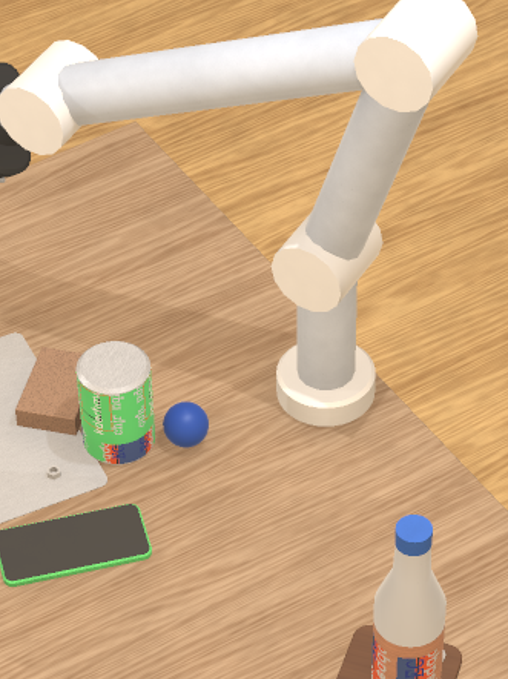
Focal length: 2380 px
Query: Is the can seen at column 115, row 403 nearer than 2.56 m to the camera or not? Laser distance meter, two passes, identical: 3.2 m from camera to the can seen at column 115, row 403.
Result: Nope.
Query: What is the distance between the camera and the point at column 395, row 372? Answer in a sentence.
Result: The camera is 4.83 m from the point at column 395, row 372.
